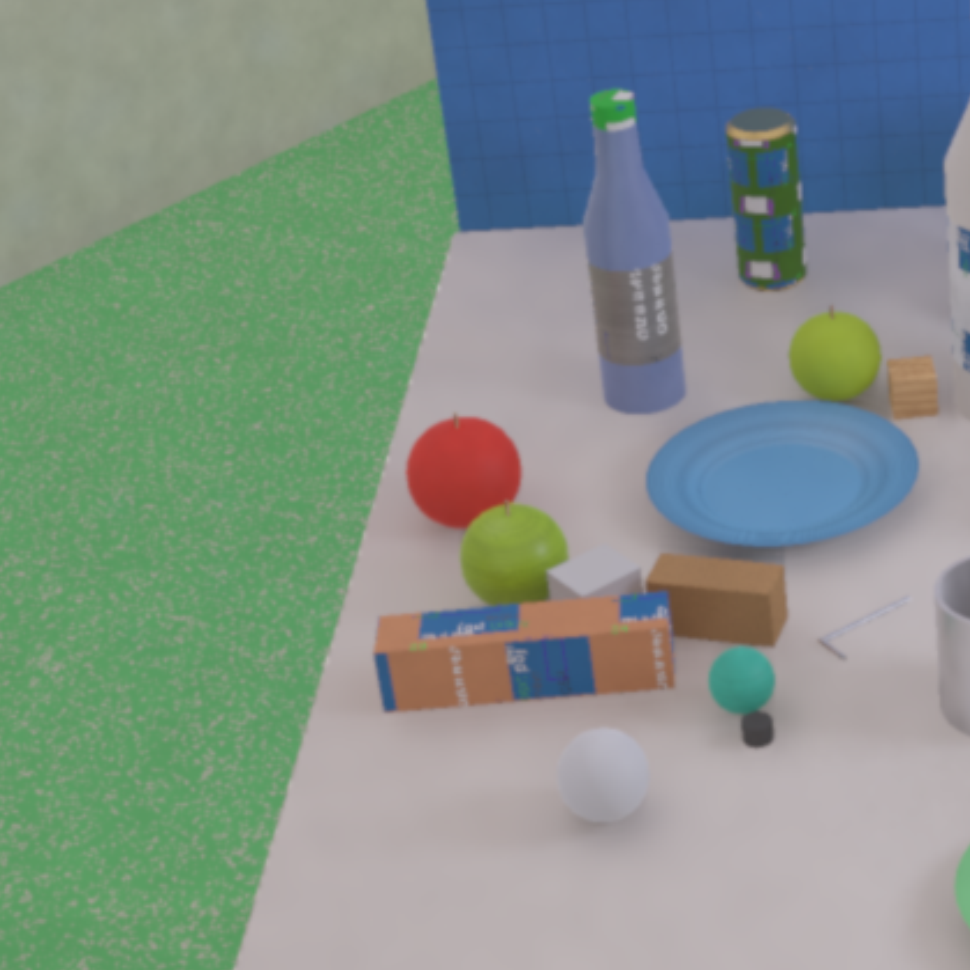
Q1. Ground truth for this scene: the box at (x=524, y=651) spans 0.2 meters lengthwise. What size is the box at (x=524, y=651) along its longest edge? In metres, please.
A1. 0.2 meters

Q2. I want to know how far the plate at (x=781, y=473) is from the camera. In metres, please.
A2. About 1.99 meters

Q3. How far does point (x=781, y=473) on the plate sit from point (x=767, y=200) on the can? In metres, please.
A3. About 0.32 meters

